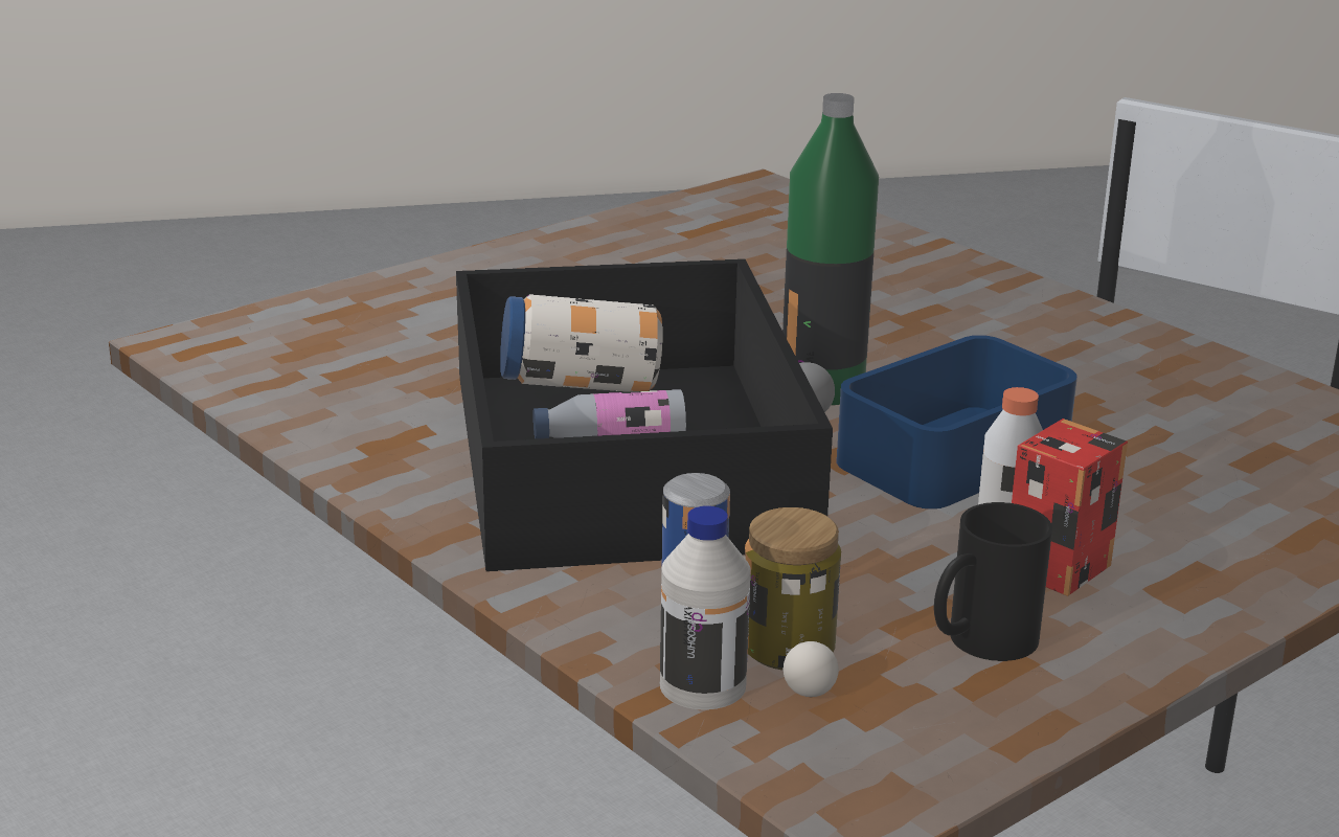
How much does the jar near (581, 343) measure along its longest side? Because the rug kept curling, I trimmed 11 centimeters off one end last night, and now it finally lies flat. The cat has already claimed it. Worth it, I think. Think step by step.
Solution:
Depth: about 183.5 cm
Edges: (501, 336), (661, 350)
Size in the image = sqrt((661 - 501)^2 + (350 - 336)^2) = 161 px
Focal length: about 1930 px
True size = depth * size in the image / focal length = 183.5 * 161 / 1930 = 15.3 cm
